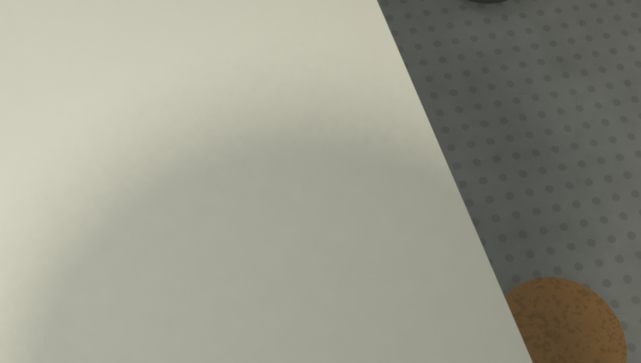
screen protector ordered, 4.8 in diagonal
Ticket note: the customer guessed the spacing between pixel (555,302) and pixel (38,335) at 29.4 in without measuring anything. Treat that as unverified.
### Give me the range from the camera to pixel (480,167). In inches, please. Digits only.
27

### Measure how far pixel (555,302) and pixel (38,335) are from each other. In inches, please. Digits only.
20.2

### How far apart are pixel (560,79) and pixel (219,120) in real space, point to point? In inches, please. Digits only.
22.7

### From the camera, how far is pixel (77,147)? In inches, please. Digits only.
7.8

